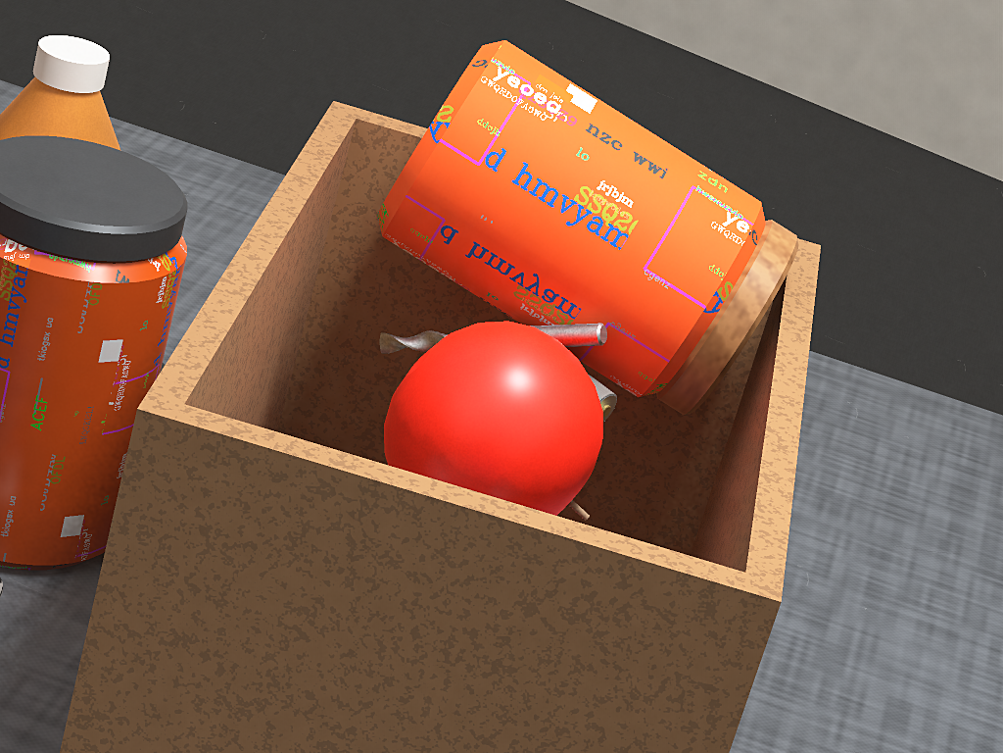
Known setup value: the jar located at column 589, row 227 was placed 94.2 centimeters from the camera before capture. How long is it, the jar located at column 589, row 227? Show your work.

Distance ≈ 94.2 cm (given)
Opposite edges: (428, 128), (751, 333)
Size in pixels = √((751 − 428)² + (333 − 128)²) = 383 px
Focal length ≈ 2840 px
True size = distance × size in pixels / focal length = 94.2 × 383 / 2840 = 12.7 cm
